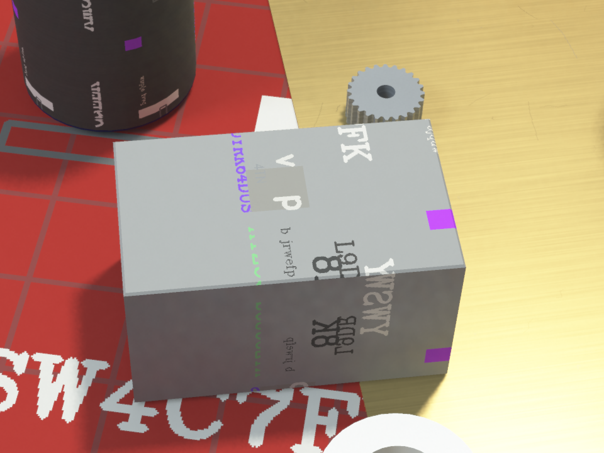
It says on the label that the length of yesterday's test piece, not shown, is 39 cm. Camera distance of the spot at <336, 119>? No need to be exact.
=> 66 cm
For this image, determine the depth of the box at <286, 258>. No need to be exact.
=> 53 cm
